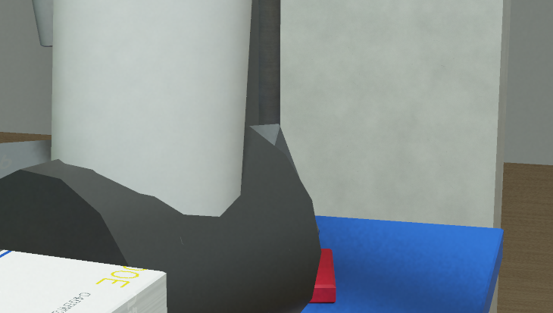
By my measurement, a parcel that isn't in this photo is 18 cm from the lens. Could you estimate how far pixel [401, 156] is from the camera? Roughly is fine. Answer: That's 202 cm.
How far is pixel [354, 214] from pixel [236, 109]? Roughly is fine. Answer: It comes to 151 cm.
